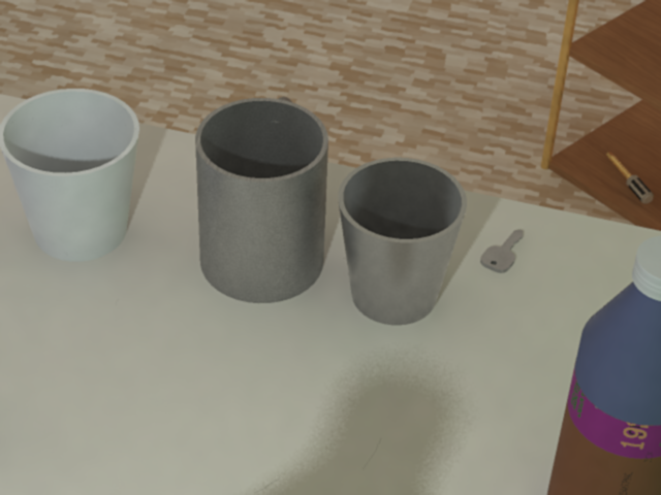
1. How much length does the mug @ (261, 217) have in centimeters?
Approximately 12.5 cm.
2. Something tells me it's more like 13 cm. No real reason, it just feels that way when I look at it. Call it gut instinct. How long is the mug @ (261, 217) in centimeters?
Approximately 12.5 cm.
